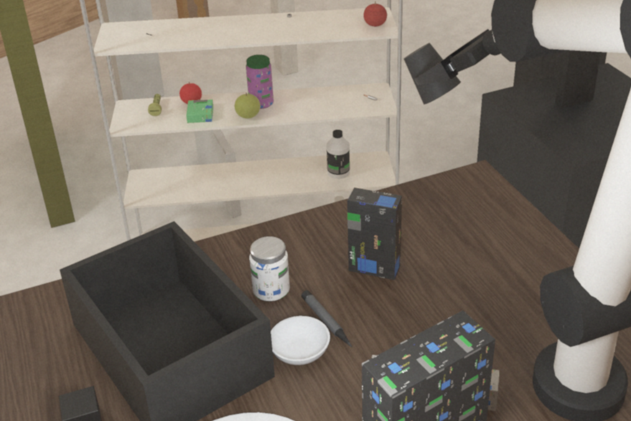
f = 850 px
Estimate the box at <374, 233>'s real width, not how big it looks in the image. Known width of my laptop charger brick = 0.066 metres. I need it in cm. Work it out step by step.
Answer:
Depth ≈ 146.1 cm
Opposite edges: (348, 233), (400, 234)
Apparent span = √((400 - 348)² + (234 - 233)²) = 52 px
Physical span = depth · apparent span / focal length = 146.1 · 52 / 850 = 8.9 cm
